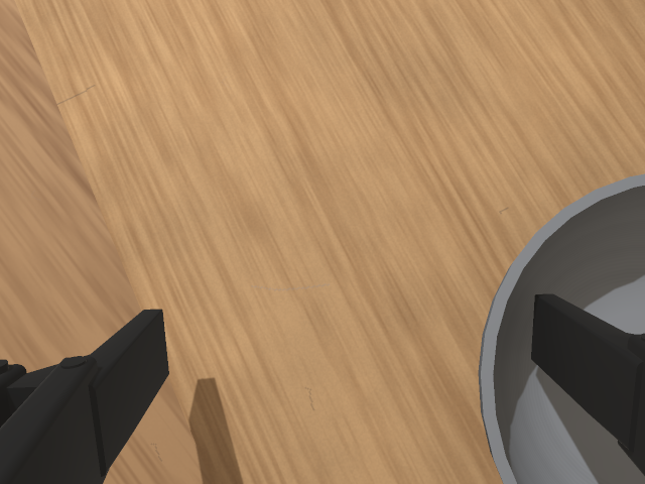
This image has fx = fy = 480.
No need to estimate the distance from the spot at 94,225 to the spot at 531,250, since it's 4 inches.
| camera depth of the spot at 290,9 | 5 inches. |
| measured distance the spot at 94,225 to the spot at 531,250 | 4 inches. |
